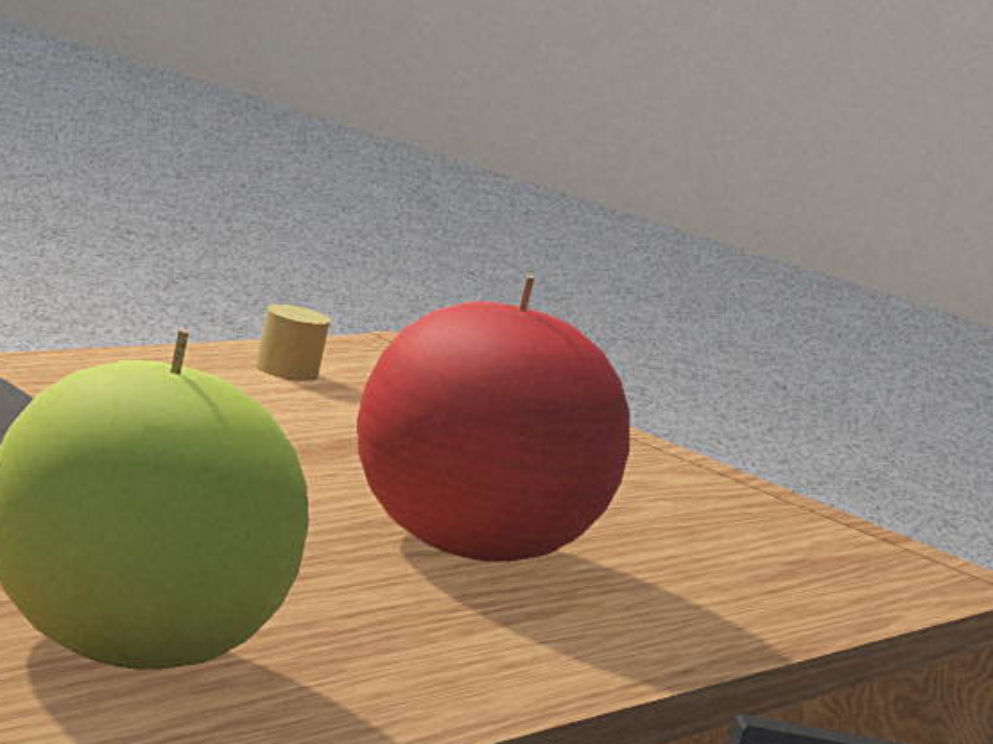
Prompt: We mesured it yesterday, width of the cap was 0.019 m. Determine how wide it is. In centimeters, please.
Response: 1.9 centimetres

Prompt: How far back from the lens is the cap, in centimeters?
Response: 75.3 centimetres

